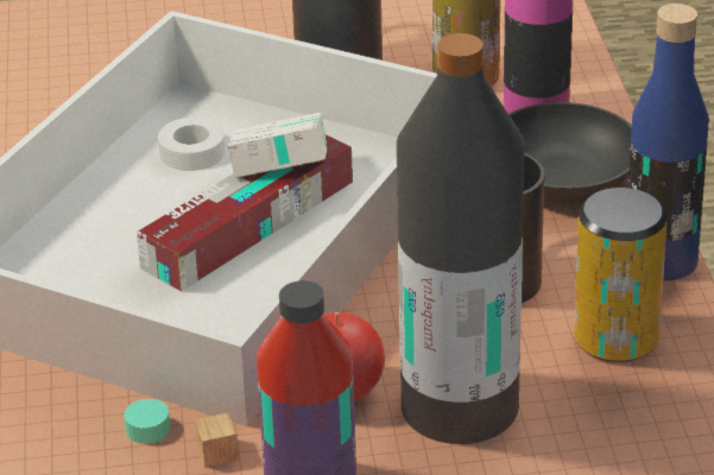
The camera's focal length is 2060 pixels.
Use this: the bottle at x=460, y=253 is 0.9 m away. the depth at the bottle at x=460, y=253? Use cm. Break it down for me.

Distance from the camera = 90.0 cm (your figure)
Answer: 90.0 cm
